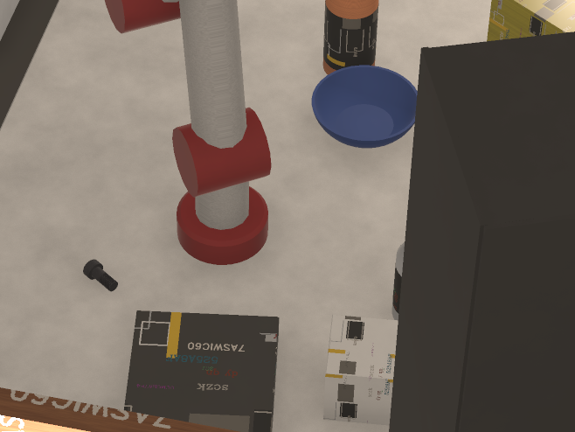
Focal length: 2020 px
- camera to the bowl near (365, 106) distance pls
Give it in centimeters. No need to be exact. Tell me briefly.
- Approximately 217 centimetres.
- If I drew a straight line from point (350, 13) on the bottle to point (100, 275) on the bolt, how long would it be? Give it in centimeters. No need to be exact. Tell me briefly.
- Roughly 39 centimetres.
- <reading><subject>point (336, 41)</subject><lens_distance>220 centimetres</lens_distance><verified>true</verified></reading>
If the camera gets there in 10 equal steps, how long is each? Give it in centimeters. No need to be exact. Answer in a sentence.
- That would be 22 centimetres.
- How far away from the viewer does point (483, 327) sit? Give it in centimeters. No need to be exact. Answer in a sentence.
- The camera is 142 centimetres from point (483, 327).
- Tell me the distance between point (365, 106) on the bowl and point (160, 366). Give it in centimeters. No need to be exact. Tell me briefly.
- 43 centimetres
